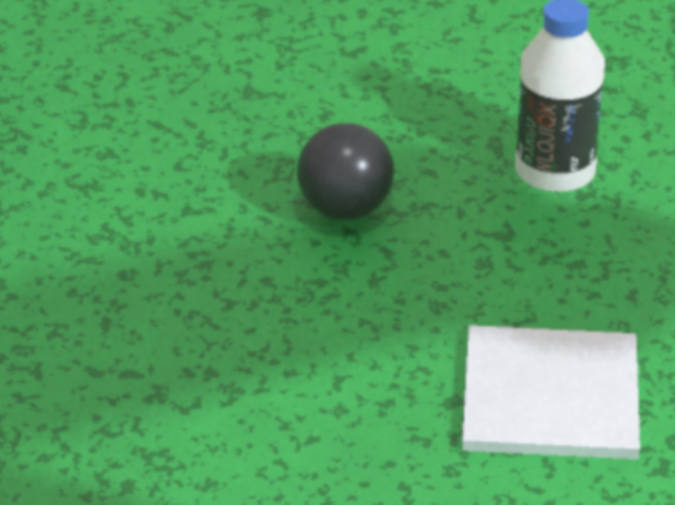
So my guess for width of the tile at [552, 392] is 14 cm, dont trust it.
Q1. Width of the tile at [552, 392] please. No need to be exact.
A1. 11 cm

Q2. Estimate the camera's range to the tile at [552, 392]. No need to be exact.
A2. 148 cm

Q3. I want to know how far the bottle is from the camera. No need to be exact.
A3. 162 cm

